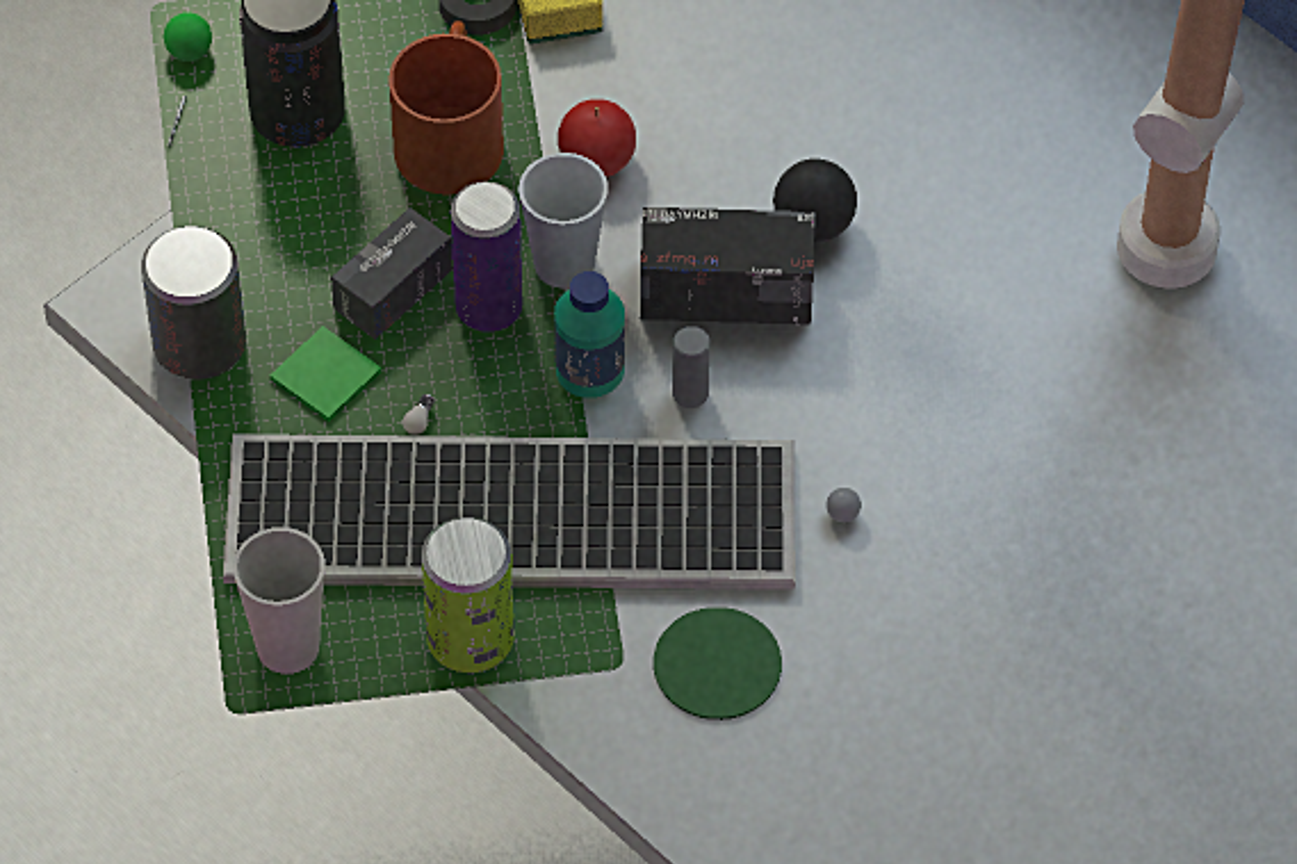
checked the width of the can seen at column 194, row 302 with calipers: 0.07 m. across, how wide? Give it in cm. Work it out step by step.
Physical size ≈ 7.0 cm (given)
Answer: 7.0 cm
